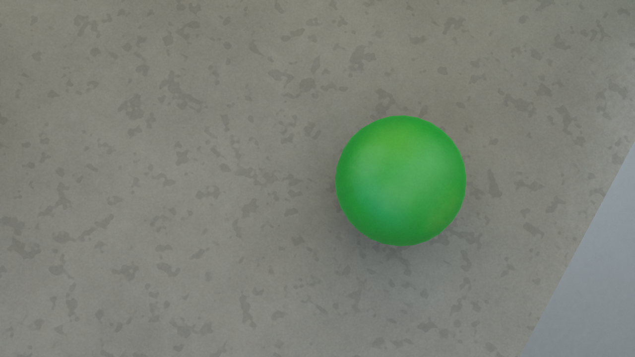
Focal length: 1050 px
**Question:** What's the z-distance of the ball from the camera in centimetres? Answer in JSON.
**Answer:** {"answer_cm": 29.9}

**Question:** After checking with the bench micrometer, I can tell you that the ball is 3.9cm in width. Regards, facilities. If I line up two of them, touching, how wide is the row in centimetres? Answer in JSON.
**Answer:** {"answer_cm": 7.8}

